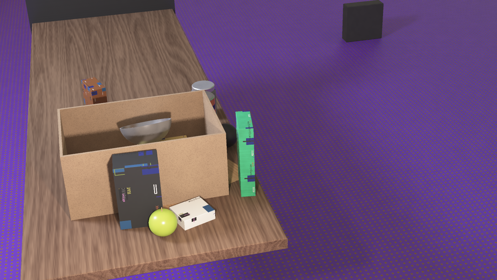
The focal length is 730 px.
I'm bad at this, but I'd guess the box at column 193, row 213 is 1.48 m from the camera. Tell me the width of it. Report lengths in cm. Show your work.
Distance ≈ 168.8 cm
Edge pixels: (177, 218), (210, 206)
Span in the image = sqrt((210 - 177)^2 + (218 - 206)^2) = 35 px
Physical span = distance * span in the image / focal length = 168.8 * 35 / 730 = 8.1 cm
